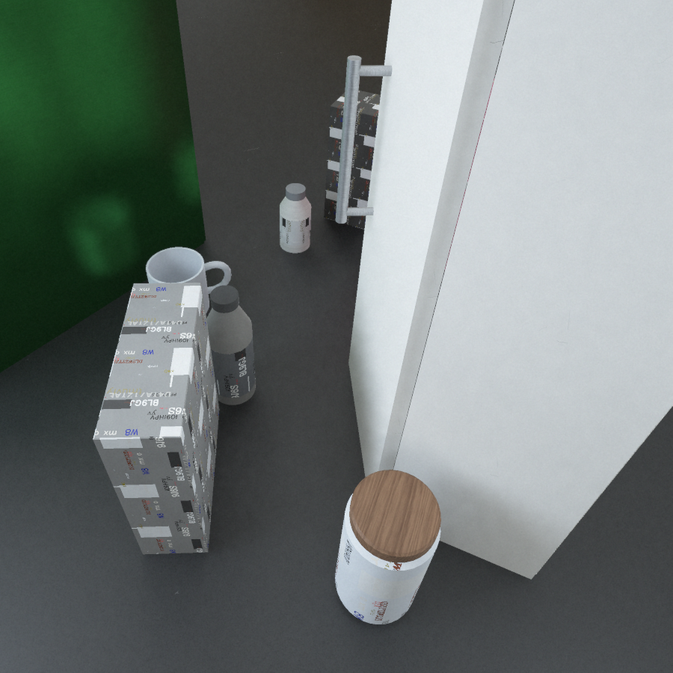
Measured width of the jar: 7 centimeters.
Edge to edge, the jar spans 7 centimeters.
